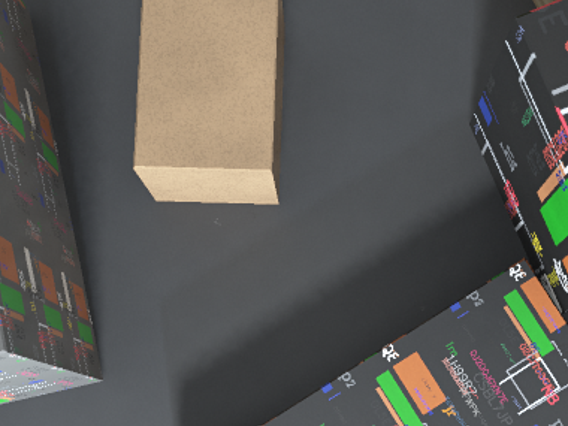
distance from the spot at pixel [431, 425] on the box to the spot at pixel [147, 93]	18.3 cm
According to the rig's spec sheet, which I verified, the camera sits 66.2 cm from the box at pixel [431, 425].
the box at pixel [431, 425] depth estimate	66.2 cm
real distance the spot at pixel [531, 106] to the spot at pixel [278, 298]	18.3 cm
